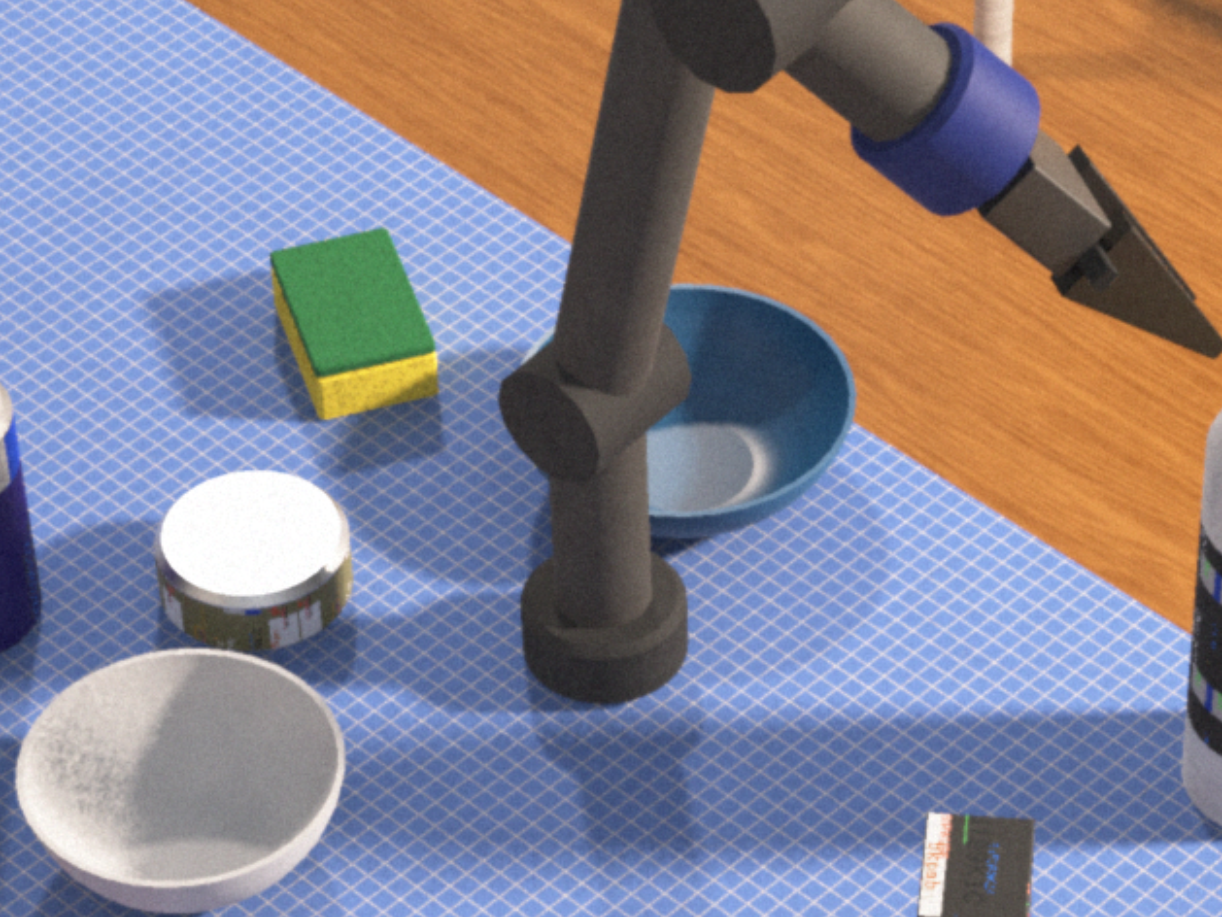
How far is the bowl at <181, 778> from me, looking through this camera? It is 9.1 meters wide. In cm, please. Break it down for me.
9.1 meters can't be right, so I'll go by the picture.
Physical size ≈ 13.4 cm
Endpoints: (16, 781), (340, 781)
Size in pixels = 340 - 16 = 324 px
Focal length ≈ 5120 px
Depth = focal length · physical size / size in pixels = 5120 · 13.4 / 324 = 211.8 cm
